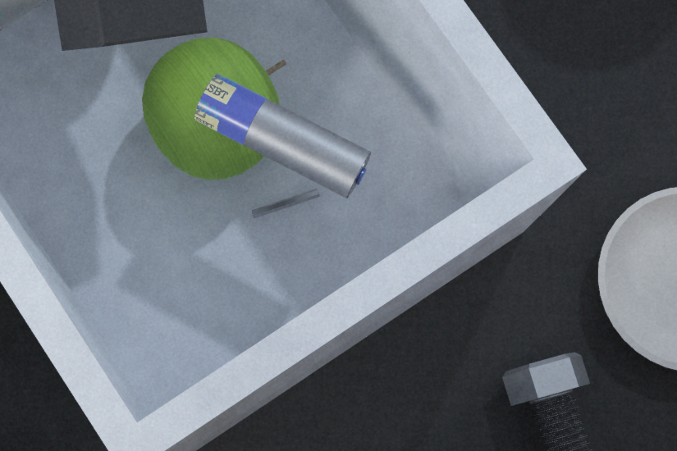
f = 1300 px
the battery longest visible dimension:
7.1 cm.
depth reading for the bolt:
55.5 cm.
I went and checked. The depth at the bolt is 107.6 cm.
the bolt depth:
107.6 cm.
